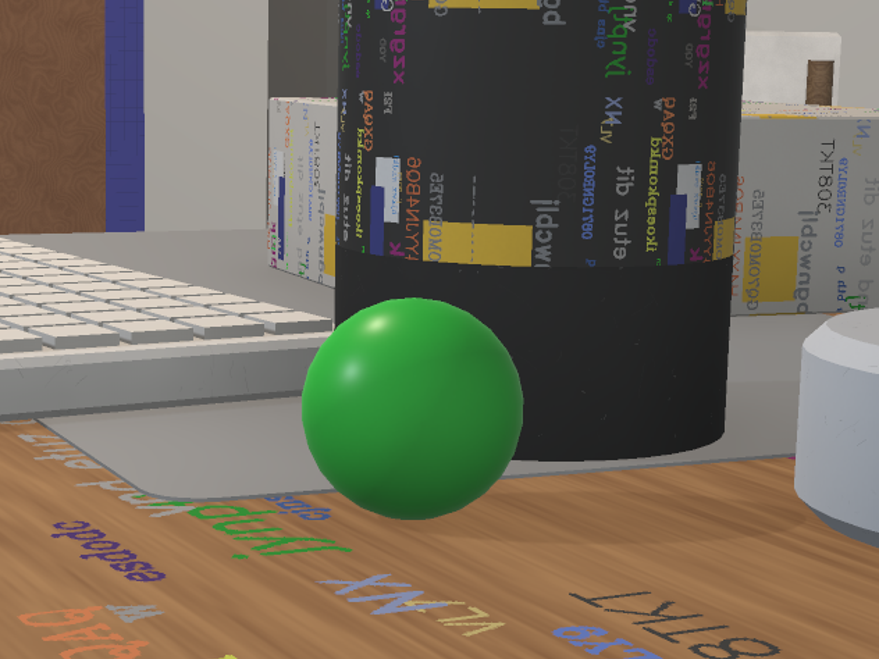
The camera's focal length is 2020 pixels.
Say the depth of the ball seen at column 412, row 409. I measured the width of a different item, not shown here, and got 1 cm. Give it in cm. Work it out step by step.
Actual size ~ 3.9 cm
Edges: (302, 408), (522, 408)
Apparent size = 522 - 302 = 220 px
Distance from the camera = focal length * actual size / apparent size = 2020 * 3.9 / 220 = 35.8 cm
